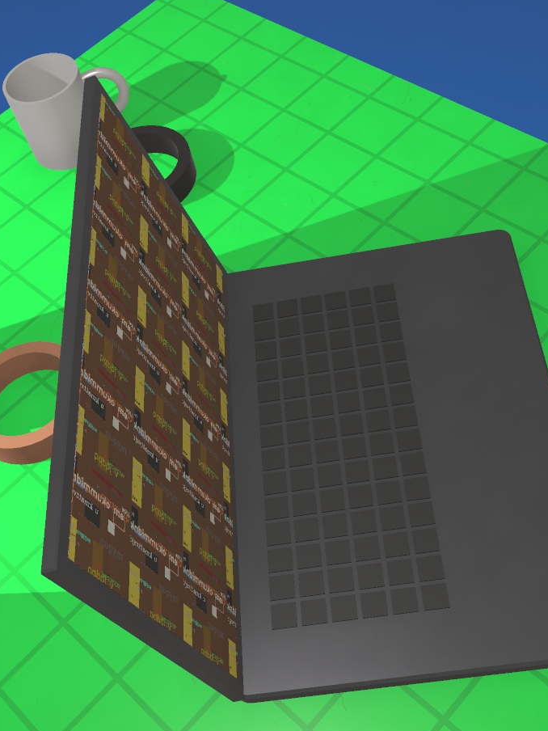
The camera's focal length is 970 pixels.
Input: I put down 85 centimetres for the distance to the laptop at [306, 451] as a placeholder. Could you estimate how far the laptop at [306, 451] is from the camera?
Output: roughly 67.3 centimetres
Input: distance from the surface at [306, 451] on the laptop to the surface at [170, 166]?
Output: roughly 34.6 centimetres
